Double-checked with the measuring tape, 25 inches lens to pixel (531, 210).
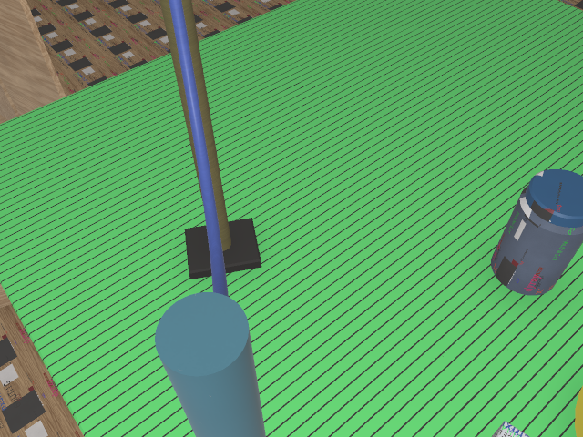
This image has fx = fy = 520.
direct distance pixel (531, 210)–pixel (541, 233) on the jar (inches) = 1
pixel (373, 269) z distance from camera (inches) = 30
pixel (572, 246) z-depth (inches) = 25
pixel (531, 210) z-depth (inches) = 25
